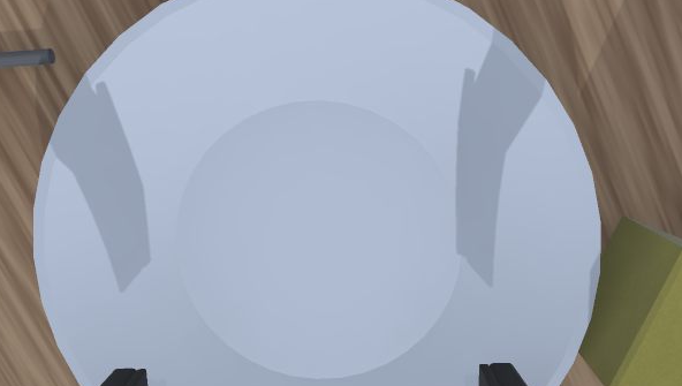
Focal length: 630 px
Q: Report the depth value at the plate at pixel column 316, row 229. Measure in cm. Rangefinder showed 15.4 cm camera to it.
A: 15.4 cm.
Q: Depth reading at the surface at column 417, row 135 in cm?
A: 14.8 cm.
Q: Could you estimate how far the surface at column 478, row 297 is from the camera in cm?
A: 15.2 cm.
